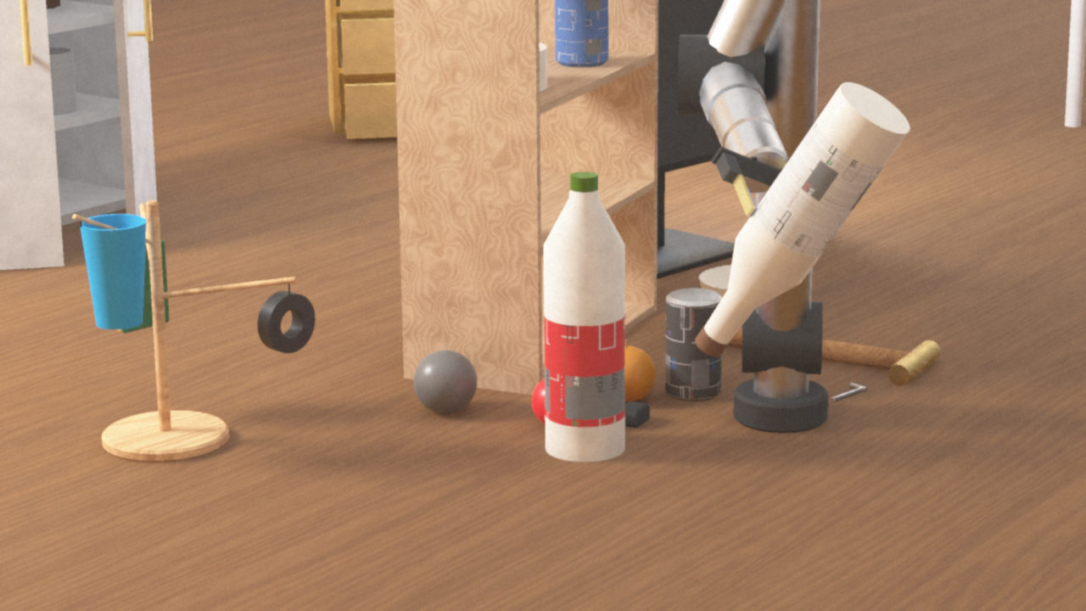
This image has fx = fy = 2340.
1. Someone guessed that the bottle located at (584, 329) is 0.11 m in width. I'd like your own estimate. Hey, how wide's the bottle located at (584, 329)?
0.09 m.
